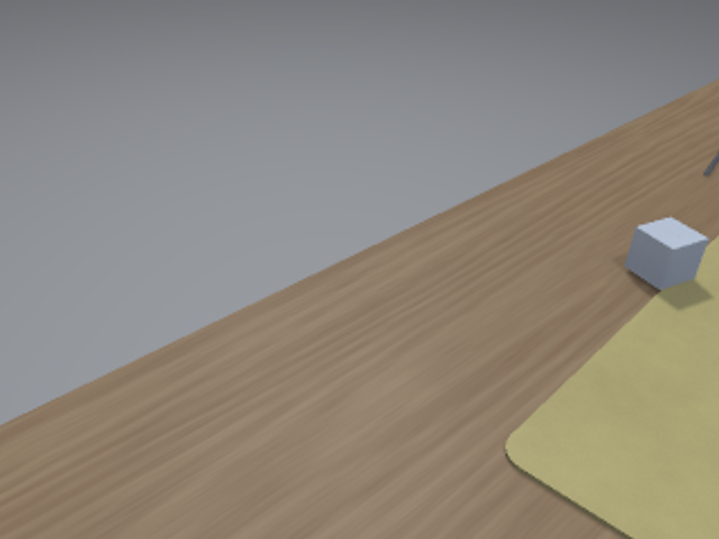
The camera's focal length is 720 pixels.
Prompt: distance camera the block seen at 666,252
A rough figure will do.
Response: 16 inches

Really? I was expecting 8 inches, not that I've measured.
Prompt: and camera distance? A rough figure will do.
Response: 16 inches

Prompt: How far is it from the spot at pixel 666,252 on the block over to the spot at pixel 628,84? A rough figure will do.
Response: 100 inches

